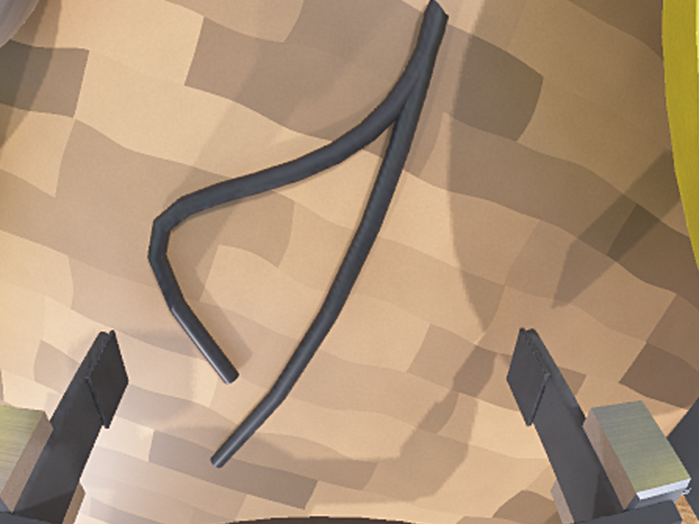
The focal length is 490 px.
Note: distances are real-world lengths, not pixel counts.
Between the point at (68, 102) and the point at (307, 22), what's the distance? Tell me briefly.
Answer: Close to 6.4 cm.
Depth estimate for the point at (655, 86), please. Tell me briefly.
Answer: It's 10.9 cm away.
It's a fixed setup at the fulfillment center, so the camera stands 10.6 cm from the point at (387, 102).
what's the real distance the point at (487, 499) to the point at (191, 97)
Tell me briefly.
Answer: It comes to 17.2 cm.
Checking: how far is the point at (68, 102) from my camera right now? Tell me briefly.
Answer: 10.5 cm from the camera.
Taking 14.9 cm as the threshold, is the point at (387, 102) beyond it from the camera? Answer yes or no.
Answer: no
